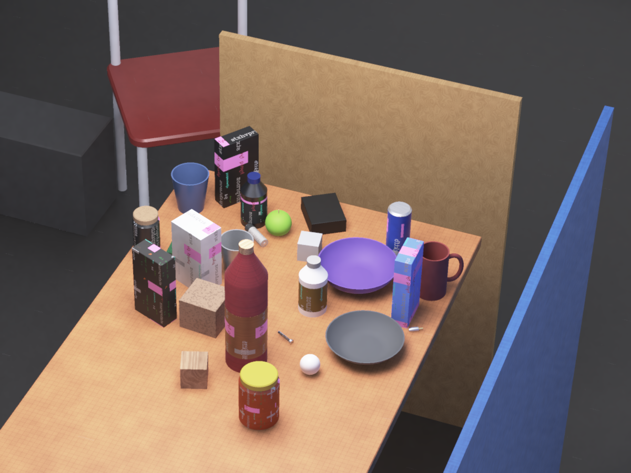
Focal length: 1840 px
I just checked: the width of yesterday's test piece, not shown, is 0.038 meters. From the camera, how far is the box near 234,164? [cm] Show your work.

Physical span ≈ 10.7 cm
Endpoints: (214, 167), (258, 166)
Span in pixels = √((258 - 214)² + (167 - 166)²) = 44 px
Distance = focal length · physical span / span in pixels = 1840 · 10.7 / 44 = 447.5 cm
